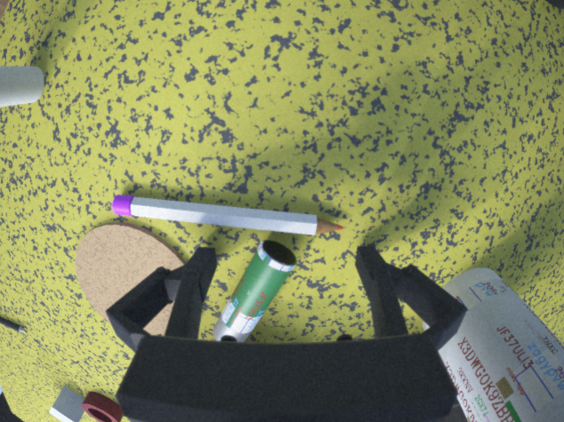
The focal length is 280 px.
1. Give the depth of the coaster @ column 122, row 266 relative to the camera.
roughly 15.5 cm
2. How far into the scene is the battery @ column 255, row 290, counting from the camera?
roughly 13.9 cm
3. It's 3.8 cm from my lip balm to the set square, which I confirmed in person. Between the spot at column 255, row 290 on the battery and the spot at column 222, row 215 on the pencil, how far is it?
roughly 4.1 cm
